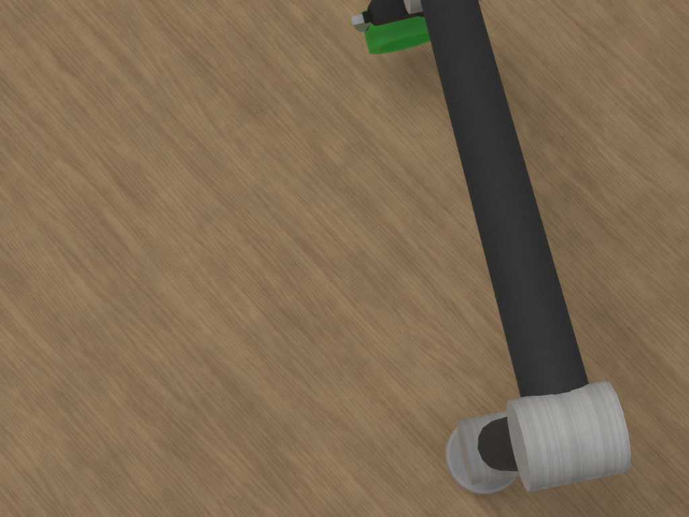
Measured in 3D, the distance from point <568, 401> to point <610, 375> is 68.9 cm.
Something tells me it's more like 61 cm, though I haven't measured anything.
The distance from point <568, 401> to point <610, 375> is 68.9 cm.
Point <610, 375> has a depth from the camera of 167.6 cm.
